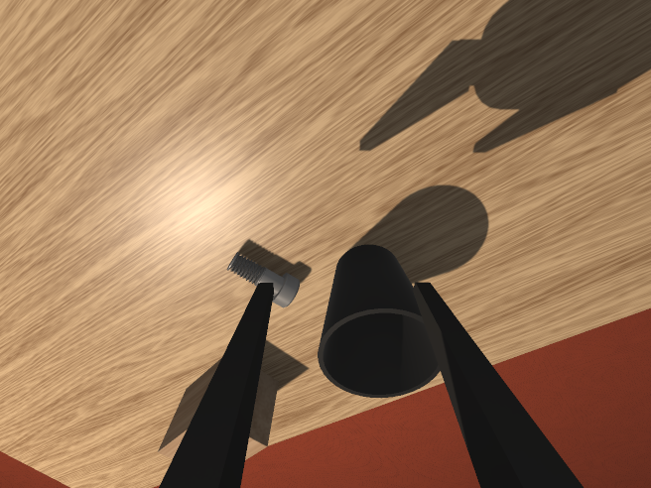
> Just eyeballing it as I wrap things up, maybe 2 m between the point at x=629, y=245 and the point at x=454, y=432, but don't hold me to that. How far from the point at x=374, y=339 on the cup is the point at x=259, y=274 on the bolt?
Approximately 0.096 m.
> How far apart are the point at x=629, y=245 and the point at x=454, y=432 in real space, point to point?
About 1.567 m.
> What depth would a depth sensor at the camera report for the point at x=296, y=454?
Its depth is about 1.624 m.
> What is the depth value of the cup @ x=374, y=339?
I'd estimate 0.228 m.
